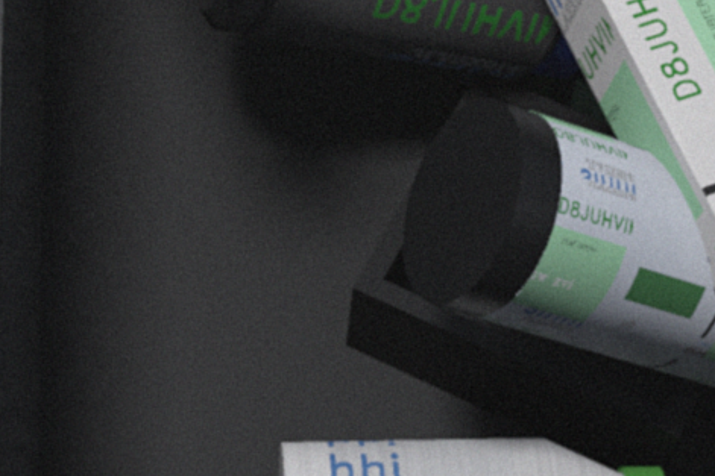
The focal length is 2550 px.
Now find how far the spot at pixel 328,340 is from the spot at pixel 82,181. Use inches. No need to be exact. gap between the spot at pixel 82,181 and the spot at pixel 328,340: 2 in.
The Euclidean distance from the spot at pixel 82,181 to the spot at pixel 328,340 measures 2 in.
